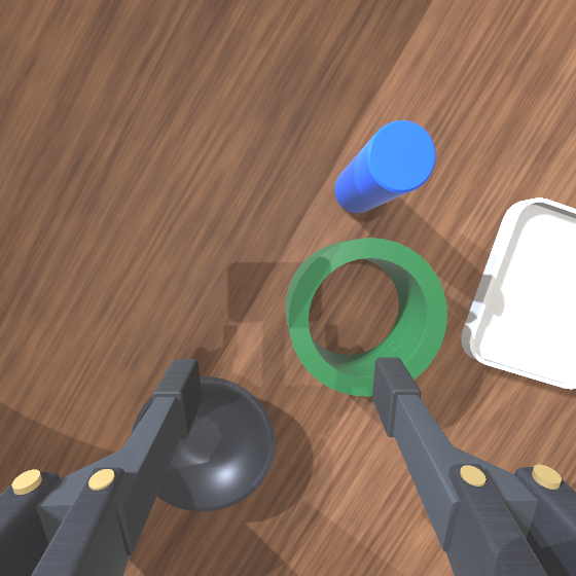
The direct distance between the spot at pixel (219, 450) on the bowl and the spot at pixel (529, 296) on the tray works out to 27 cm.
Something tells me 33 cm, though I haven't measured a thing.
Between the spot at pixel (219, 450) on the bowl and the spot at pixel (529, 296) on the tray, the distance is 27 cm.
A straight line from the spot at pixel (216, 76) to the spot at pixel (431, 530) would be 39 cm long.
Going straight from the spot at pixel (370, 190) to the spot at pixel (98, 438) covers 27 cm.
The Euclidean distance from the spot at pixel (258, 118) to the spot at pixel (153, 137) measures 8 cm.
